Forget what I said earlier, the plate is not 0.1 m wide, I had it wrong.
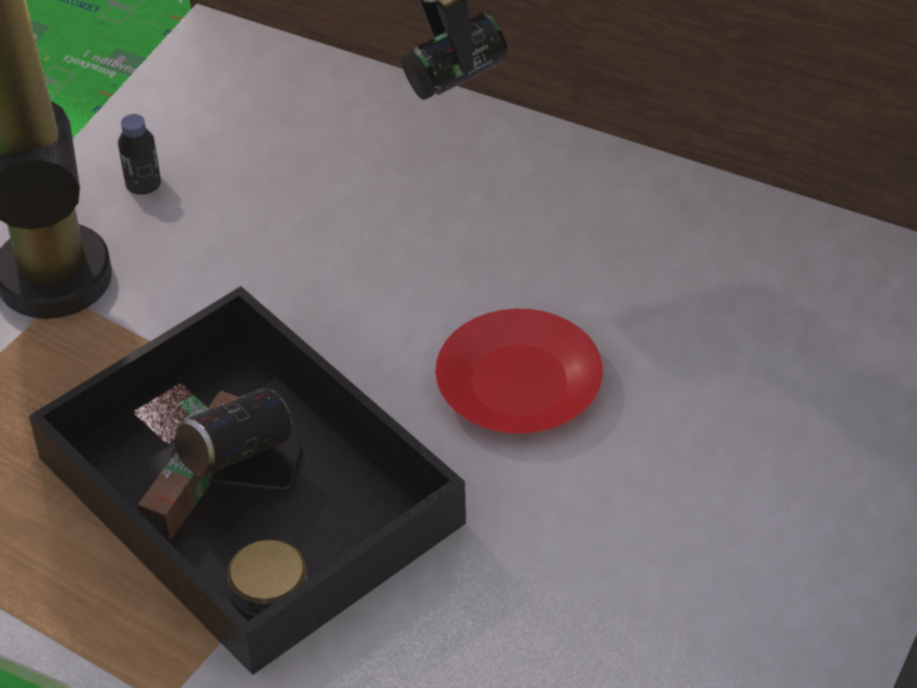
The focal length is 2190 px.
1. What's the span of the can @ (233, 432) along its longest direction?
About 0.13 m
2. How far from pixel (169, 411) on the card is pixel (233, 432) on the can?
About 0.09 m
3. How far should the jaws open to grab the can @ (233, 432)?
About 0.07 m
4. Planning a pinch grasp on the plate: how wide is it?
About 0.19 m
